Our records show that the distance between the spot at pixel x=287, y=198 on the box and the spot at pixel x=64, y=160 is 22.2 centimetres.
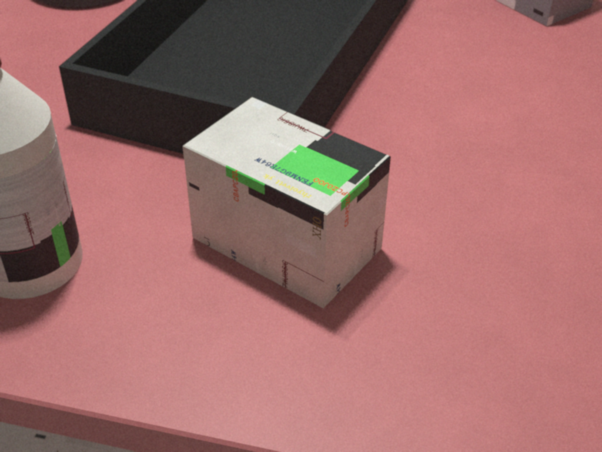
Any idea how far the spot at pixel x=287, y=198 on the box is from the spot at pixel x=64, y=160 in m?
0.222
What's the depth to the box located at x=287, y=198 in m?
0.465
